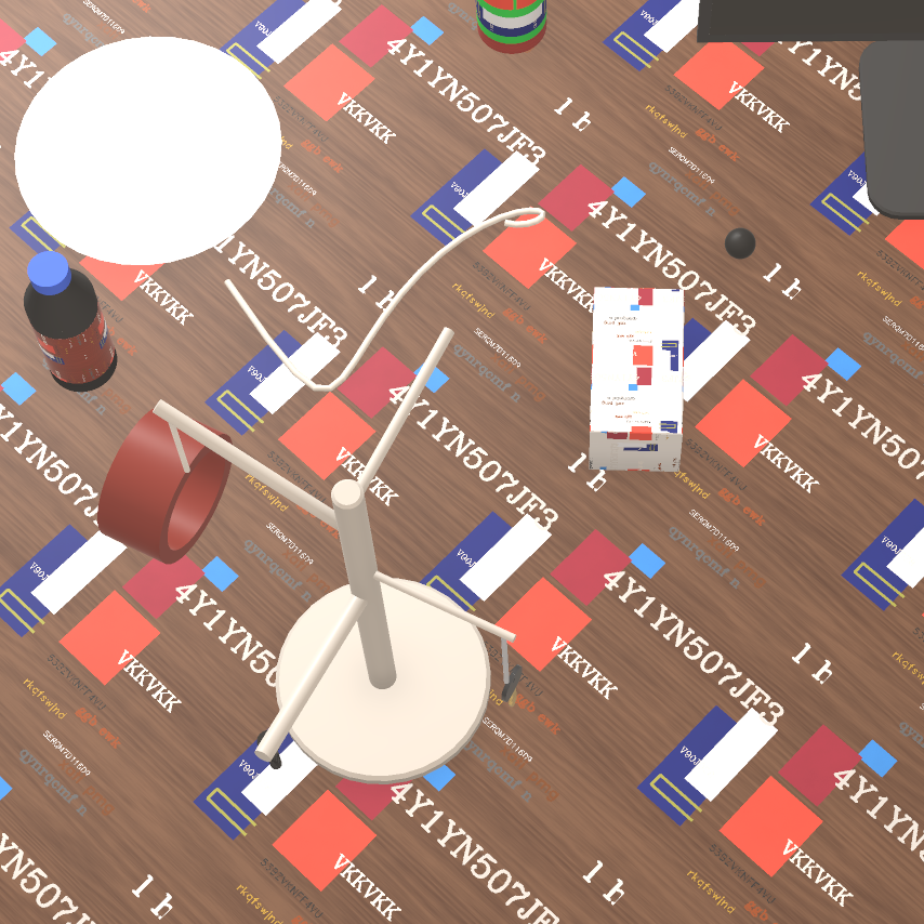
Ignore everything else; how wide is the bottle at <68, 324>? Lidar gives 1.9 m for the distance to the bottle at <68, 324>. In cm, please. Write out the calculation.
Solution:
Distance ≈ 190.0 cm, as given
Endpoints: (34, 334), (100, 308)
Size in the image = √((100 - 34)² + (334 - 308)²) = 71 px
Focal length ≈ 2540 px
Real size = distance · size in the image / focal length = 190.0 · 71 / 2540 = 5.3 cm
